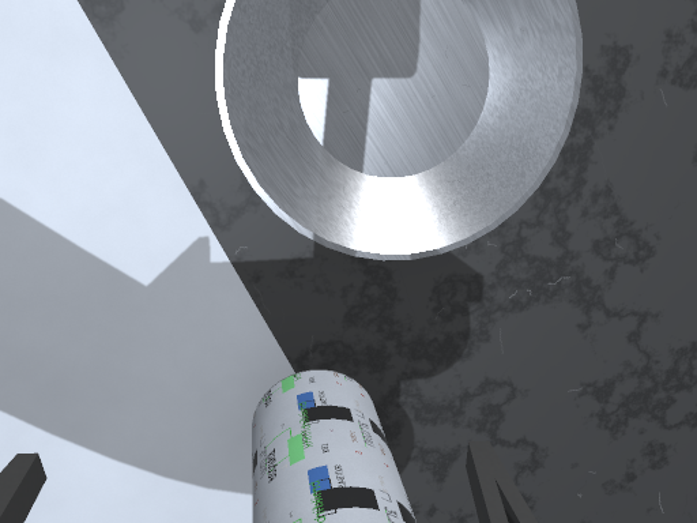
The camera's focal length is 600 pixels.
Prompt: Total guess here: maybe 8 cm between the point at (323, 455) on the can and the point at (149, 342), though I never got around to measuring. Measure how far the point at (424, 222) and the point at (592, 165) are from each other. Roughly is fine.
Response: approx. 10 cm

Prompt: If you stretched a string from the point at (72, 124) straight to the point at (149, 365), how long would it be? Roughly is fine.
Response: approx. 12 cm

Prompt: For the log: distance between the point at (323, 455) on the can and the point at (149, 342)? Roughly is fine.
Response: approx. 11 cm

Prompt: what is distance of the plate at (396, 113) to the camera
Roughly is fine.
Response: approx. 28 cm

